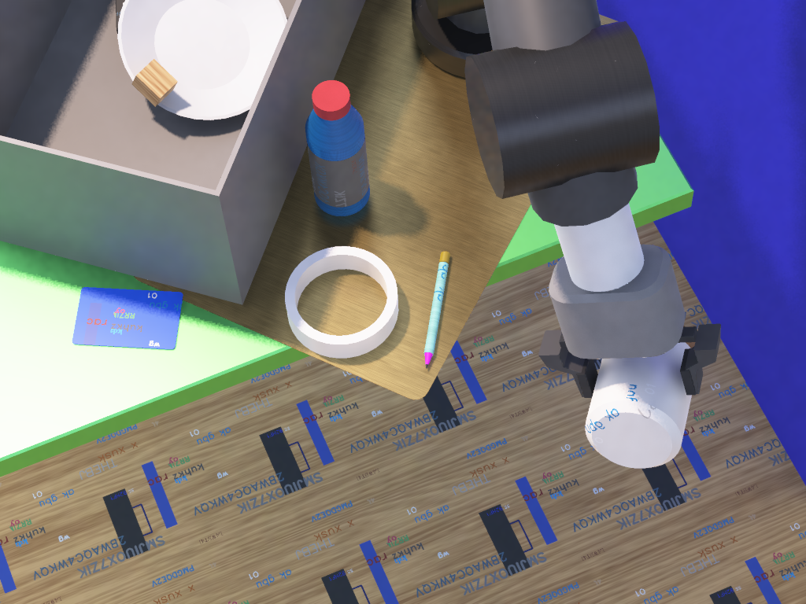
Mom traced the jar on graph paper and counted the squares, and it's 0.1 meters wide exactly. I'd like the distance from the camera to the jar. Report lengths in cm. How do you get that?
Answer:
Physical size = 10.0 cm (from the question)
Edges: (594, 390), (688, 410)
Apparent size = √((688 − 594)² + (410 − 390)²) = 96 px
Focal length ≈ 2000 px
Distance from the camera = focal length × physical size / apparent size = 2000 × 10.0 / 96 = 208.3 cm
